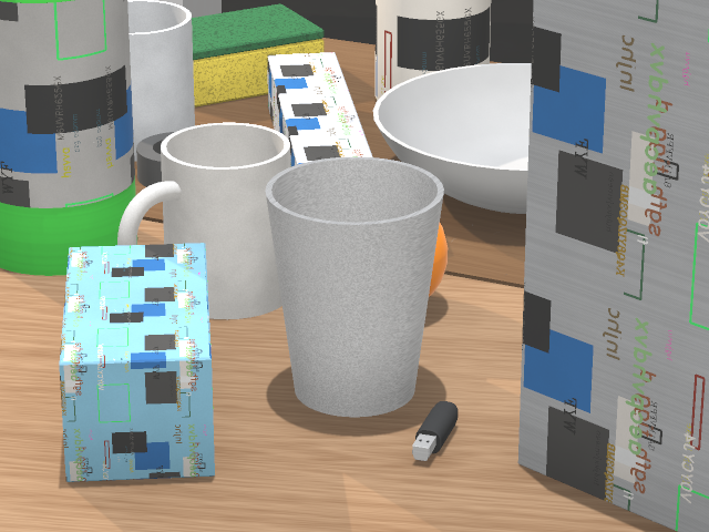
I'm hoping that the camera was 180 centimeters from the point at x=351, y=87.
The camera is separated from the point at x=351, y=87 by 151.3 centimeters.
